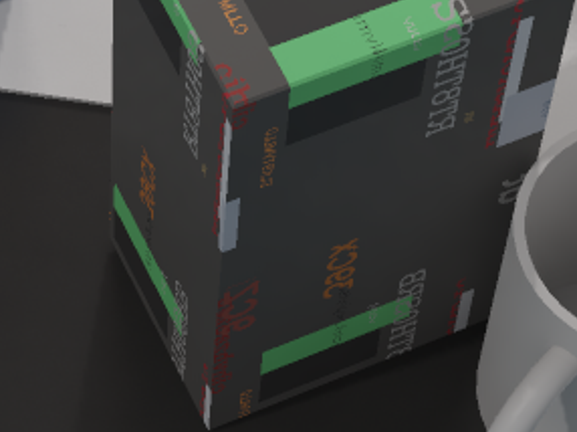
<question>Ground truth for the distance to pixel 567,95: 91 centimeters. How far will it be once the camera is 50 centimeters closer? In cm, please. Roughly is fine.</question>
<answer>41 centimeters</answer>
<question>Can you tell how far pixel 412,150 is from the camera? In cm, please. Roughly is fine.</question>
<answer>~76 centimeters</answer>
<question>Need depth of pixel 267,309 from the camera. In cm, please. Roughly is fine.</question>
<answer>~80 centimeters</answer>
